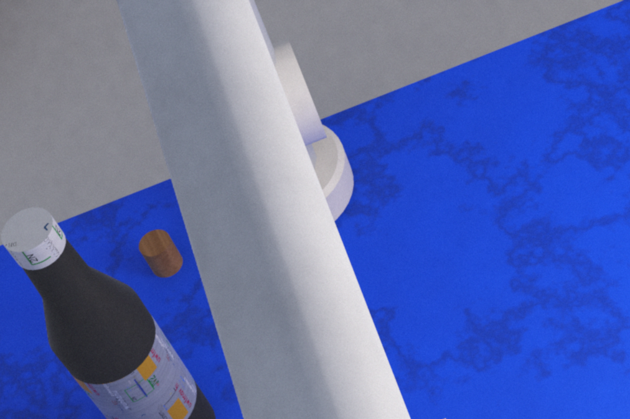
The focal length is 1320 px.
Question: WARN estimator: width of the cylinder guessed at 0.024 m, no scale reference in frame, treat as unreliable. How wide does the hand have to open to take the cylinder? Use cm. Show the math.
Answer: Depth ≈ 95.7 cm
Edge pixels: (146, 262), (174, 244)
Apparent span = √((174 − 146)² + (262 − 244)²) = 33 px
Real span = depth × apparent span ÷ focal length = 95.7 × 33 ÷ 1320 = 2.4 cm
